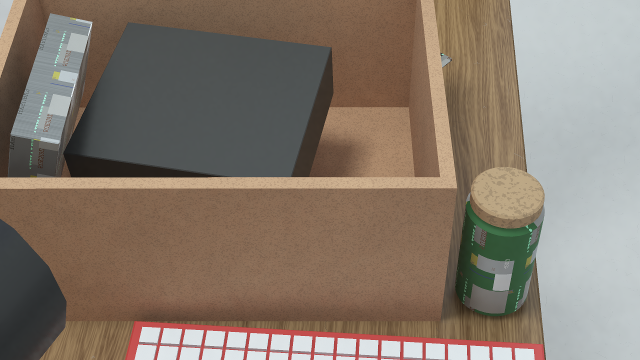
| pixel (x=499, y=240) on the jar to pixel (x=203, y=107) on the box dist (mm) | 287 |
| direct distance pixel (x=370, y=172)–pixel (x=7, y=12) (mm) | 1896 |
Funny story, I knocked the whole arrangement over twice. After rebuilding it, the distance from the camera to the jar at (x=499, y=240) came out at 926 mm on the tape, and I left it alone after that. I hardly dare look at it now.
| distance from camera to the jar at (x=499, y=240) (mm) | 926 |
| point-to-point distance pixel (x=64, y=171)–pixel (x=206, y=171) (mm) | 262 |
